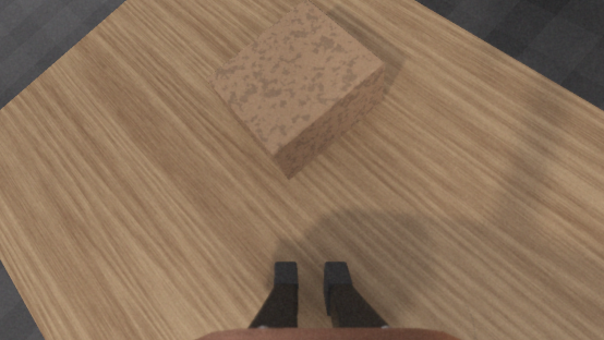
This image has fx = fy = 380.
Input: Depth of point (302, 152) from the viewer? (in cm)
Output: 17.2
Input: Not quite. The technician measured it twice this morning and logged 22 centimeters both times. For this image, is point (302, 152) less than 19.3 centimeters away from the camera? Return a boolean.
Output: false
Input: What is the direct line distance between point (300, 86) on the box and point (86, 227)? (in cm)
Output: 17.2
